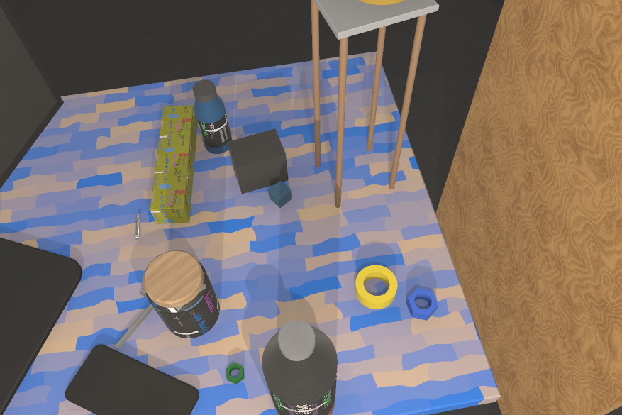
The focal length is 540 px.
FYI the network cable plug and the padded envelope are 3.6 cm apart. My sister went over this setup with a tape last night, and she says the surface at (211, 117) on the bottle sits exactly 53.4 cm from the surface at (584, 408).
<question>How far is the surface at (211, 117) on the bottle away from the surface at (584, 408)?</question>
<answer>53.4 cm.</answer>
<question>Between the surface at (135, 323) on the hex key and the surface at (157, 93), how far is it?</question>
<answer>28.9 cm.</answer>
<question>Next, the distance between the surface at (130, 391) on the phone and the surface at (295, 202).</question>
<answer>23.3 cm.</answer>
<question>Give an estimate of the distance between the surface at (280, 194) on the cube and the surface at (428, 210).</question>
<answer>15 cm.</answer>
